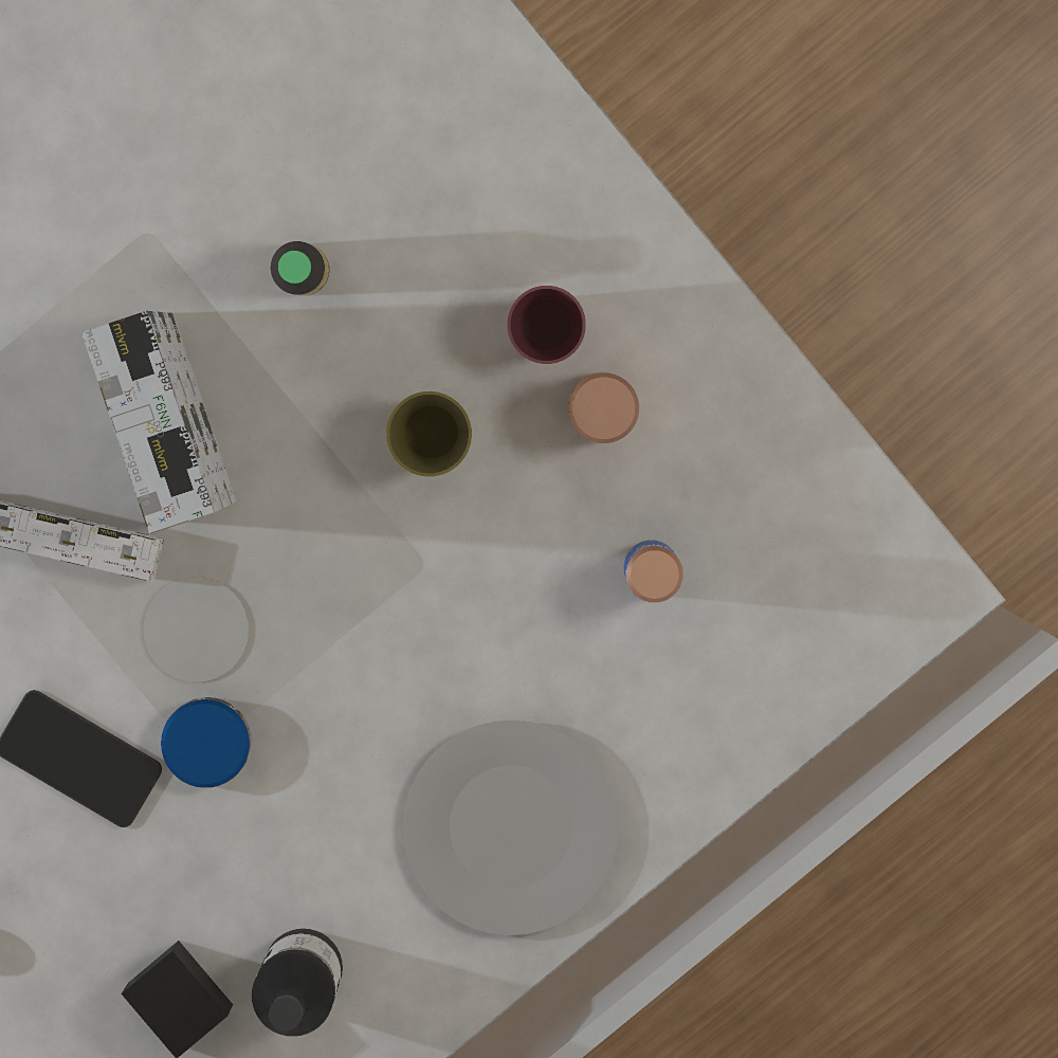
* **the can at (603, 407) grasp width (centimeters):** 7
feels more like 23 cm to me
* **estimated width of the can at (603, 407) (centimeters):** 7
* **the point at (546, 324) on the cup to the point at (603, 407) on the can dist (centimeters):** 15
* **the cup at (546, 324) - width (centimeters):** 7
